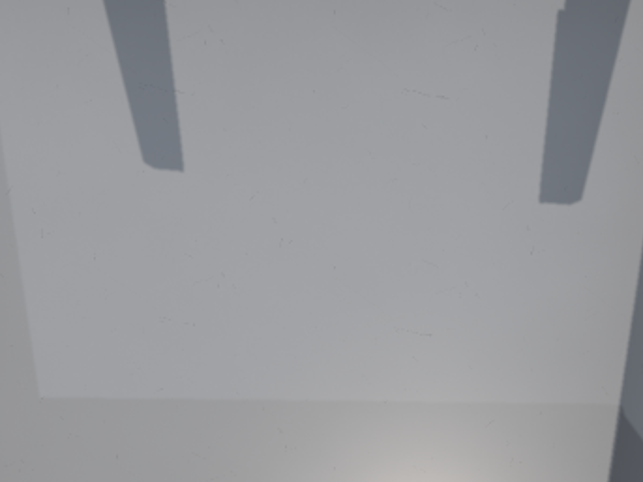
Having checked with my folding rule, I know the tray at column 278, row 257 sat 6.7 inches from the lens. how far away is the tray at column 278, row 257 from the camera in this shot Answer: 6.7 inches.
